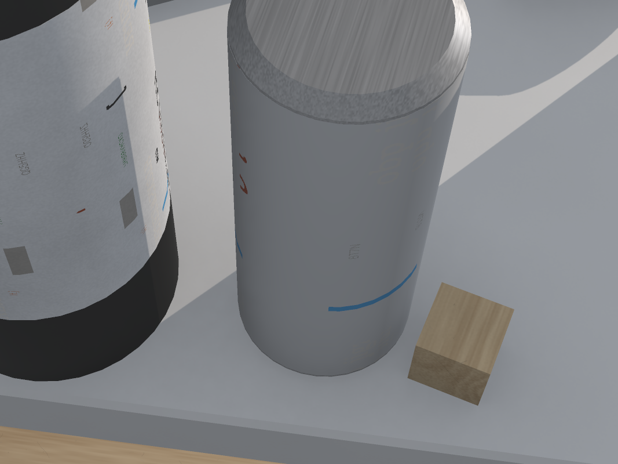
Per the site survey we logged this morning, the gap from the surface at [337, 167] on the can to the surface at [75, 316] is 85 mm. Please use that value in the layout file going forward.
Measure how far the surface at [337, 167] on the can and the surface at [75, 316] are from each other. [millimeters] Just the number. 85
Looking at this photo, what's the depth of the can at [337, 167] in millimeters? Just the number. 212
